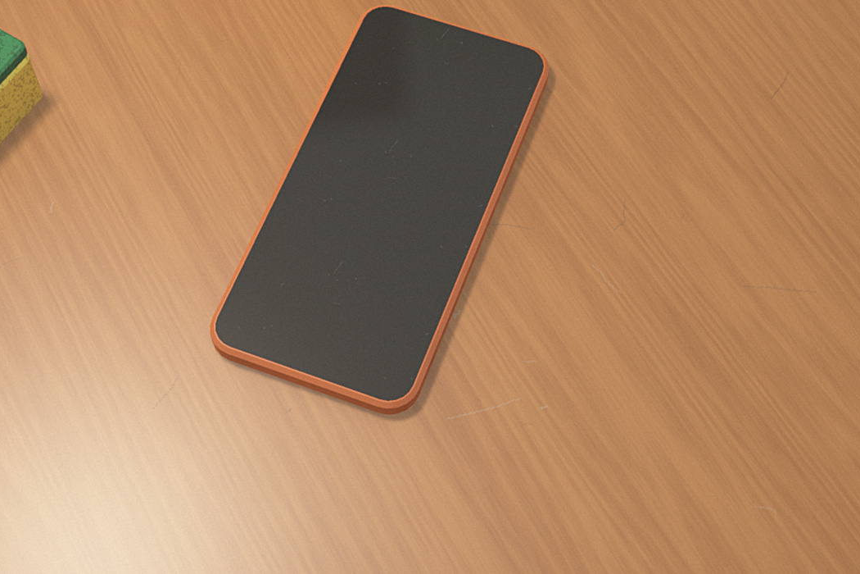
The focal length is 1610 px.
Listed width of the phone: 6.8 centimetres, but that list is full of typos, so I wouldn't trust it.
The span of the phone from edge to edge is 7.4 centimetres.
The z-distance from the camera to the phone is 55.6 centimetres.
